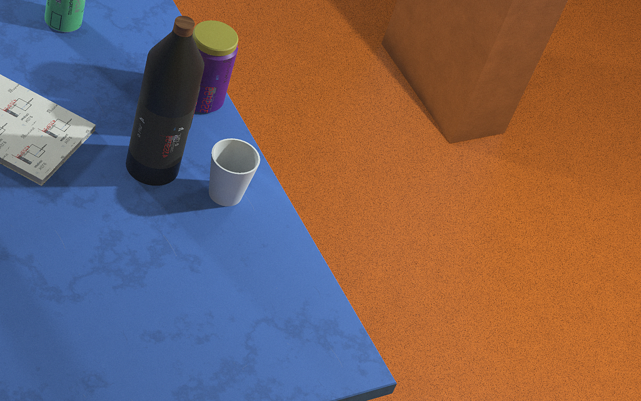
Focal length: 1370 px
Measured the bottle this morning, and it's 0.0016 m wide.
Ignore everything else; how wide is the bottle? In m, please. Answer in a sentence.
That 0.0016 m doesn't fit this picture. I'd estimate 0.09 m.
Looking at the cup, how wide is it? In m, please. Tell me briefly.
roughly 0.07 m
